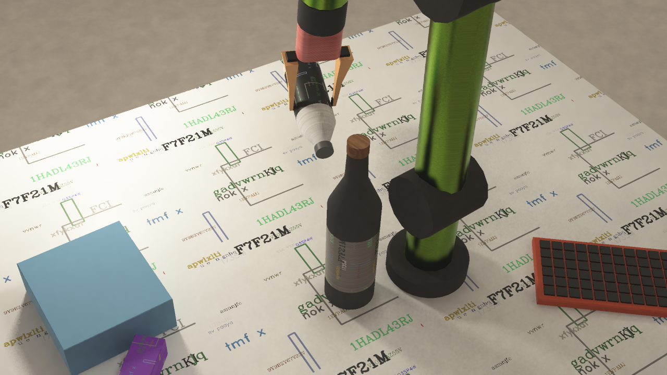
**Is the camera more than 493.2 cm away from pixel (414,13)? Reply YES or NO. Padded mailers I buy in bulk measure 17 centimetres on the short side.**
NO

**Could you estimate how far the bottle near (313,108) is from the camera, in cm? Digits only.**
138.4

